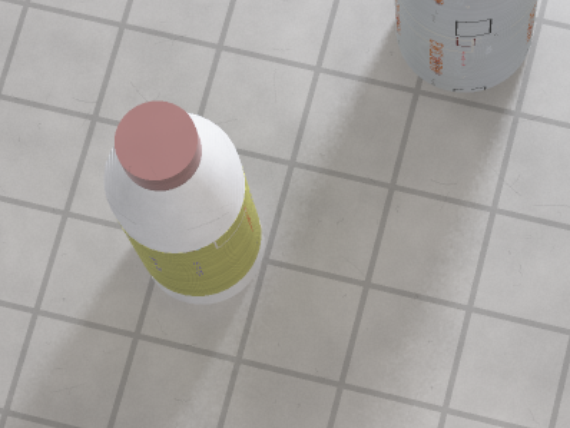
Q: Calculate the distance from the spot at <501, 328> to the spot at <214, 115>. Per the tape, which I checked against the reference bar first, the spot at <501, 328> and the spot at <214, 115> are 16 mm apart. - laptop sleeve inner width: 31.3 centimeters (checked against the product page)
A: About 15.9 centimeters, going by the photo. Is 16 mm a typo?
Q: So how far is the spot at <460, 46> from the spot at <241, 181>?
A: 11.5 centimeters.
